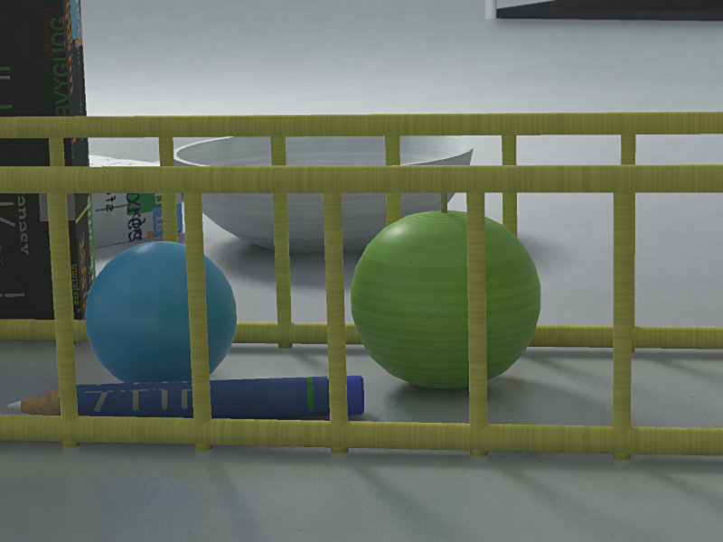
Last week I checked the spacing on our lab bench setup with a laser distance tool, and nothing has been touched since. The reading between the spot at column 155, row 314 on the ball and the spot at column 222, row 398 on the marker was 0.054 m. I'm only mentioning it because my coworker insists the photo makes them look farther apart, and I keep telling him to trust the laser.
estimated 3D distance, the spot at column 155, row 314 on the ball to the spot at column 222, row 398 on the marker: 0.054 m
